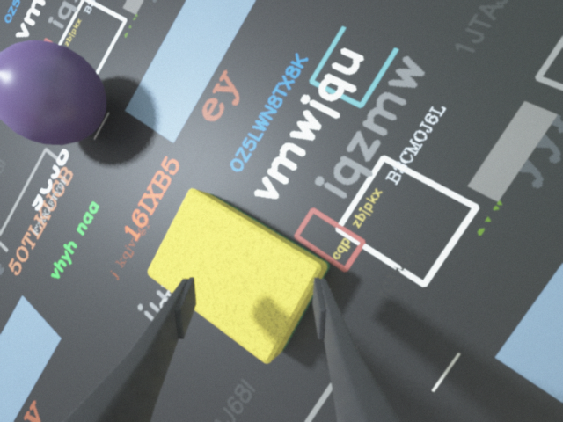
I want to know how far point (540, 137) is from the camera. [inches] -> About 6.6 inches from the camera.
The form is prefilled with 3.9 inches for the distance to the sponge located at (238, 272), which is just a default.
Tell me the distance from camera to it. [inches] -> Estimated at 7.3 inches.
